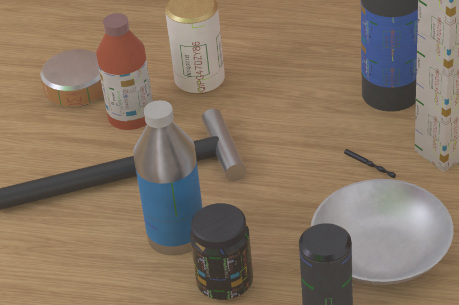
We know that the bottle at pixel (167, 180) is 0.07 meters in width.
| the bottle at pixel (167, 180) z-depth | 1.47 meters |
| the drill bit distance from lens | 1.67 meters |
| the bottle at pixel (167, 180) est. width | 0.07 meters |
